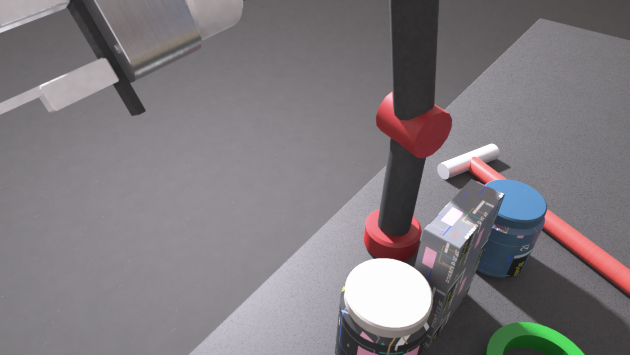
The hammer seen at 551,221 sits 652 millimetres from the camera.
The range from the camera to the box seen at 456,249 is 423 millimetres.
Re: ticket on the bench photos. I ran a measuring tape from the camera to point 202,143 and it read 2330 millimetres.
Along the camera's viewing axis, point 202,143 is 2330 millimetres out.
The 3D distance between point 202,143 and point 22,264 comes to 925 millimetres.
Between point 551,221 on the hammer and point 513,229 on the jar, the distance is 155 millimetres.
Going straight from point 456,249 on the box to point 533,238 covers 206 millimetres.
